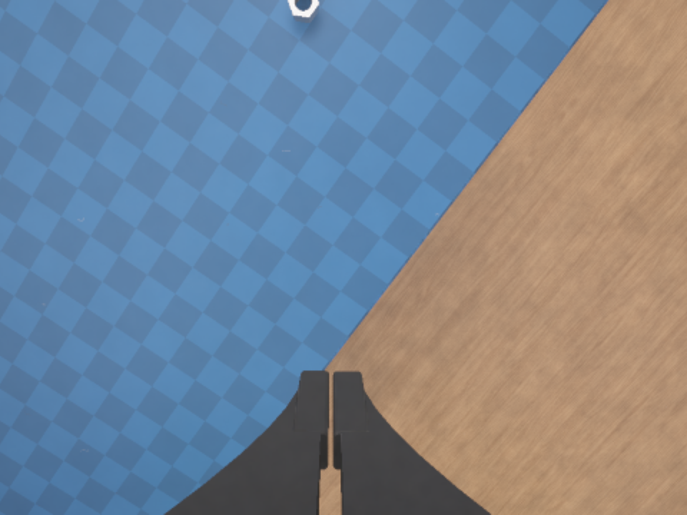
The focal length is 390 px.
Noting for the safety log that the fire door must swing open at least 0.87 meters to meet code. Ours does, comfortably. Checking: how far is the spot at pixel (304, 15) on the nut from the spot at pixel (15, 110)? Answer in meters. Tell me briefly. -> They're about 0.194 meters apart.
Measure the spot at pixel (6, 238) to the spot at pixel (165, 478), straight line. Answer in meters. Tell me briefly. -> It's about 0.204 meters.
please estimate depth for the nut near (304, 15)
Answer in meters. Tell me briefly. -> The nut near (304, 15) sits about 0.225 meters away.
